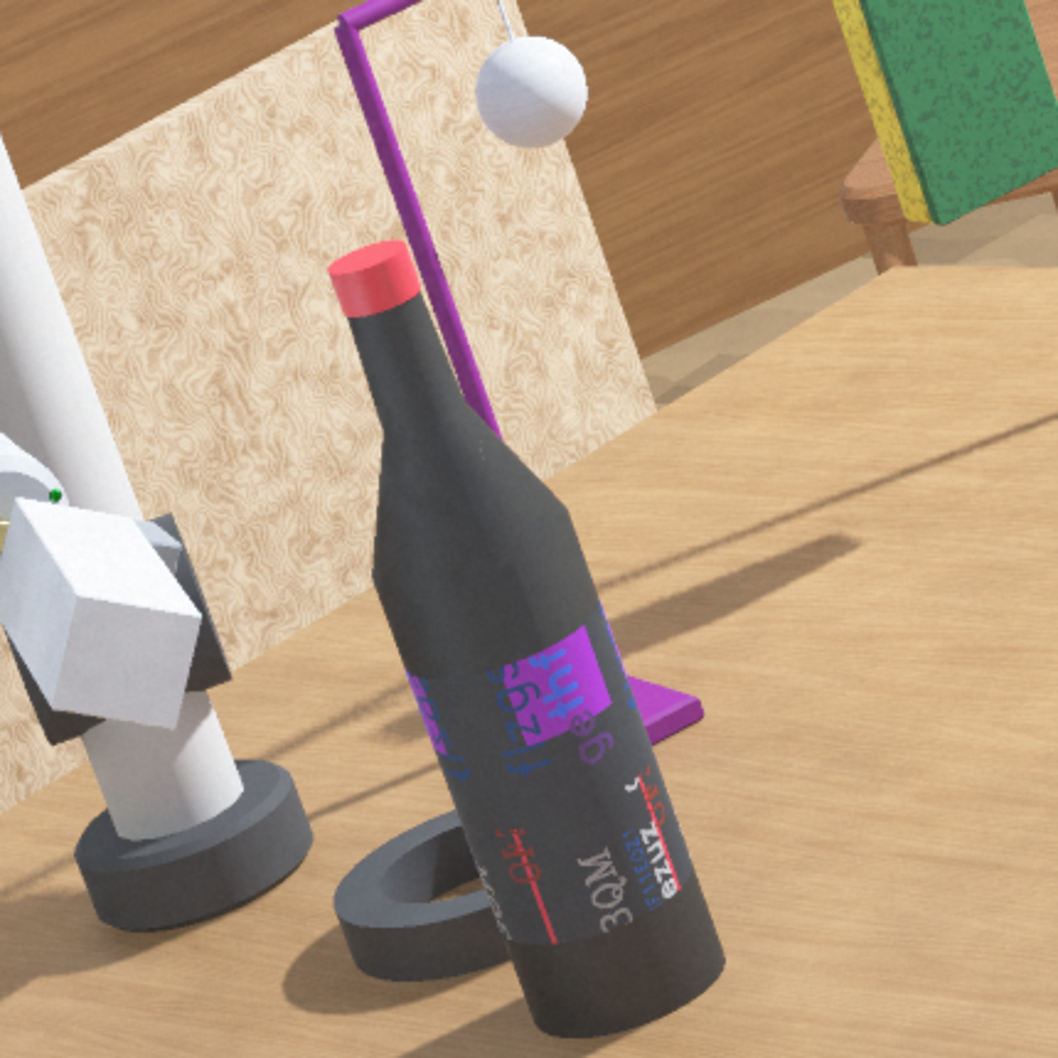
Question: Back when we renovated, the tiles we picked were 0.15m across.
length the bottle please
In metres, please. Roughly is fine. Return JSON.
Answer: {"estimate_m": 0.3}

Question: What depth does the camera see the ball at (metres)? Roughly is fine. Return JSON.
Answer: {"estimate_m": 2.3}

